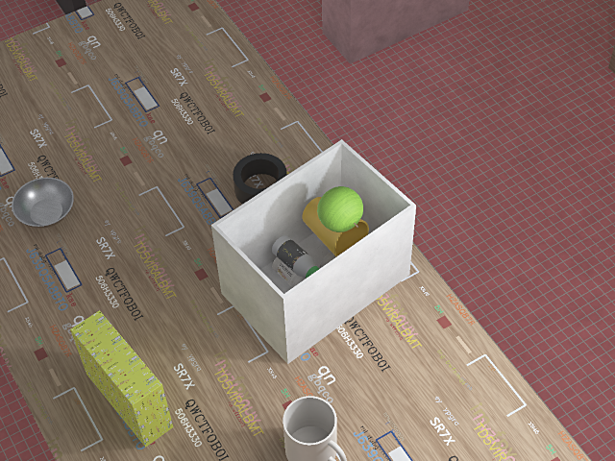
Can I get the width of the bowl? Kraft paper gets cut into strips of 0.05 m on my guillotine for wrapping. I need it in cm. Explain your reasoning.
Depth ≈ 224.7 cm
Endpoints: (12, 203), (72, 203)
Size in pixels = 72 - 12 = 60 px
Focal length ≈ 1130 px
Real size = depth * size in pixels / focal length = 224.7 * 60 / 1130 = 11.9 cm
